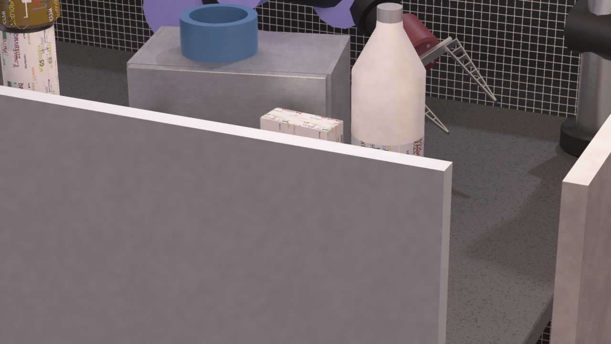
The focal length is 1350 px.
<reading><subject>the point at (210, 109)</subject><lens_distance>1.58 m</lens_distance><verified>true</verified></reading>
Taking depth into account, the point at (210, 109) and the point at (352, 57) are 0.65 m apart.
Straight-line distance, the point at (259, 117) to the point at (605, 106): 0.5 m.
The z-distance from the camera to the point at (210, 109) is 1.58 m.
